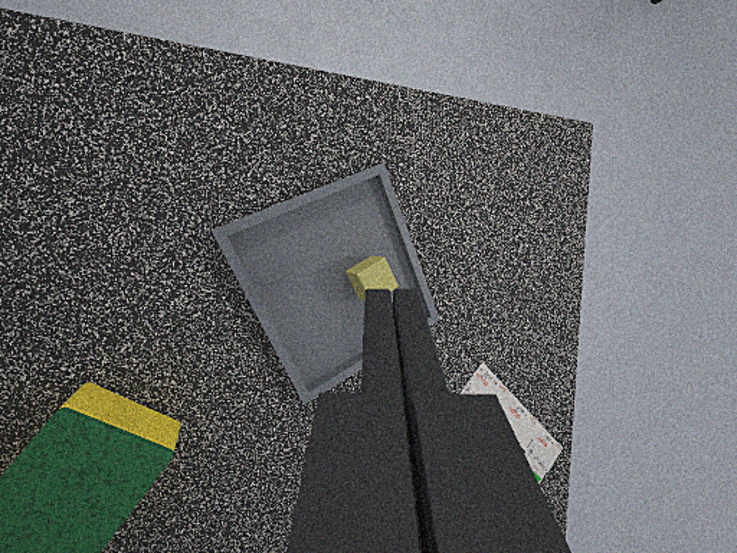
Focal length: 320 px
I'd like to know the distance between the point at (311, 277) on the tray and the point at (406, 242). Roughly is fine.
0.09 m.
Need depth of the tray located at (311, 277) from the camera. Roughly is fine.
0.26 m.
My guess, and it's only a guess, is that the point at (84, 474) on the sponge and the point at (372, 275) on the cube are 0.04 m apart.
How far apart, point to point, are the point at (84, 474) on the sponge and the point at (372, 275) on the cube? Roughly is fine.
0.22 m.
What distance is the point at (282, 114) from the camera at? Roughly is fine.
0.24 m.
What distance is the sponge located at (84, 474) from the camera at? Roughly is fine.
0.18 m.
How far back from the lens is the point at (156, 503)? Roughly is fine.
0.24 m.
